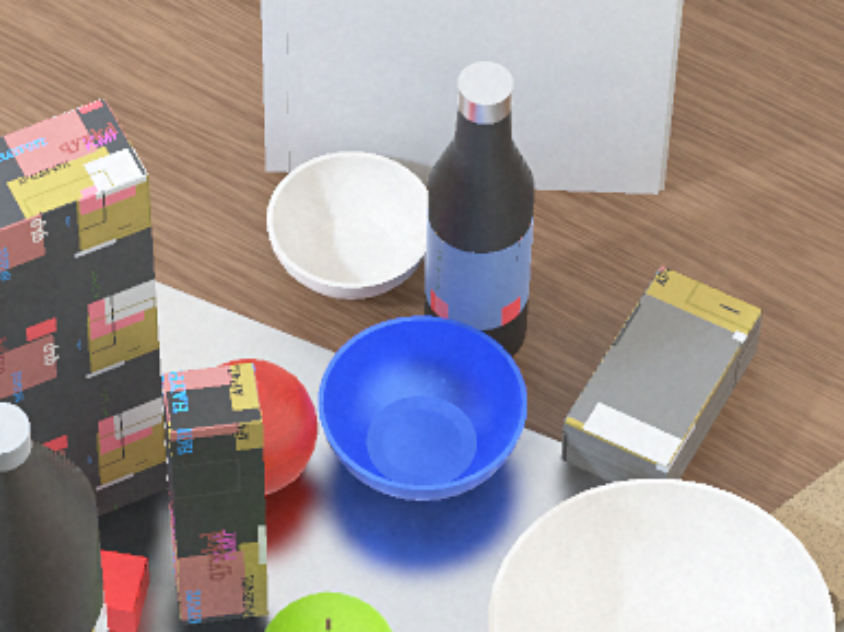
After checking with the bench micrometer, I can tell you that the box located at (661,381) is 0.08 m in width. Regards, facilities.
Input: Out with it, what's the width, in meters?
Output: 0.08 m
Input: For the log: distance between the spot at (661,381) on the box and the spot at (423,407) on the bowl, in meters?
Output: I get 0.16 m.
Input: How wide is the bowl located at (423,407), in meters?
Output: 0.13 m wide.
